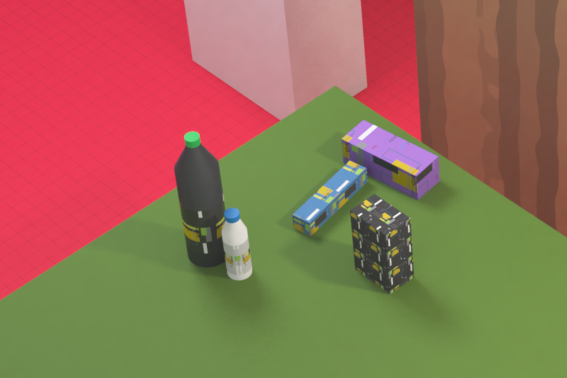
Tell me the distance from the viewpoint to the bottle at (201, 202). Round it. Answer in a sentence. The z-distance from the camera to the bottle at (201, 202) is 422 centimeters.
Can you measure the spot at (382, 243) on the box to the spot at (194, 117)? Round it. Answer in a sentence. Between the spot at (382, 243) on the box and the spot at (194, 117), the distance is 178 centimeters.
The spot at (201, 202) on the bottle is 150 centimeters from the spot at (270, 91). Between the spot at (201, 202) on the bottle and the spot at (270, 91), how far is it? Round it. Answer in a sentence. The spot at (201, 202) on the bottle and the spot at (270, 91) are 150 centimeters apart.
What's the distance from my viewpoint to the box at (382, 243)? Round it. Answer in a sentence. The box at (382, 243) sits 393 centimeters from the camera.
